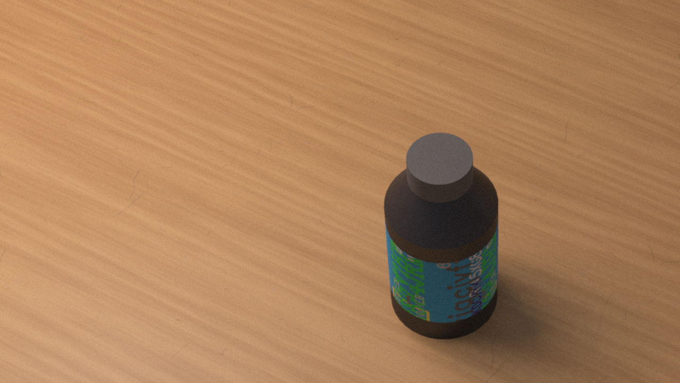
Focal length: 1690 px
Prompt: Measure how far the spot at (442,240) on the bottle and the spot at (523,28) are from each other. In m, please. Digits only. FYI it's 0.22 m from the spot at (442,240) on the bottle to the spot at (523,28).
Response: 0.22

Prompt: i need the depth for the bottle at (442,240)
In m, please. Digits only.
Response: 0.75

